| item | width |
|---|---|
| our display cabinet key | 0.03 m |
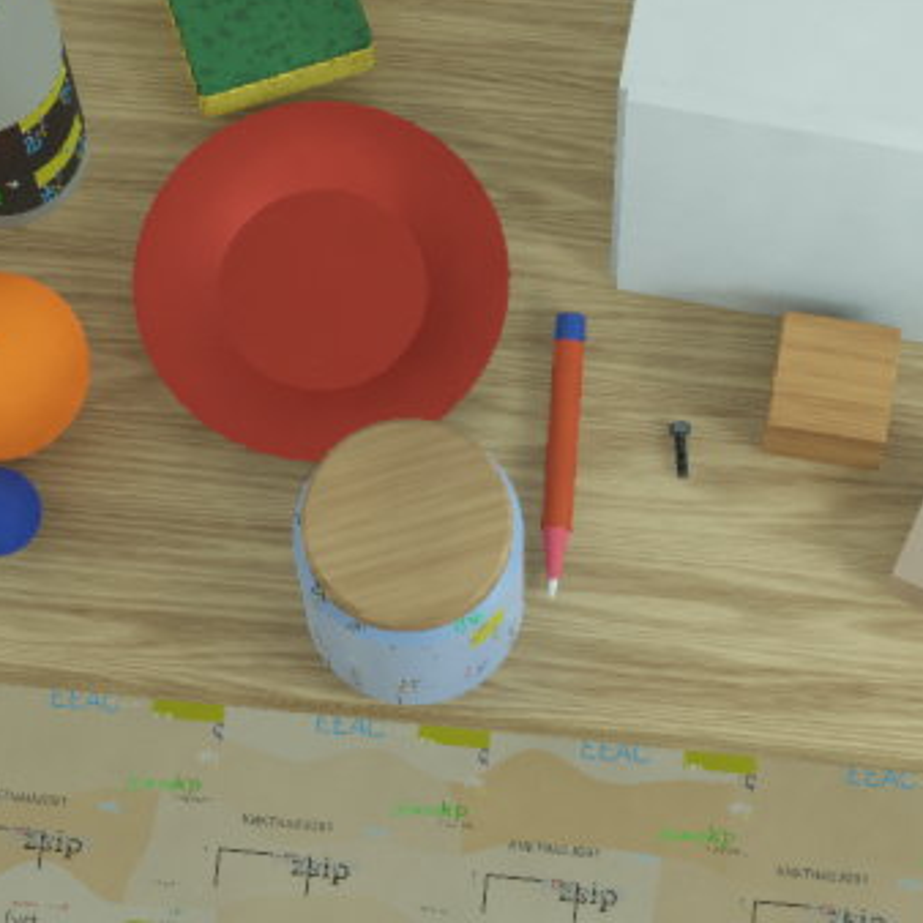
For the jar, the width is 0.08 m.
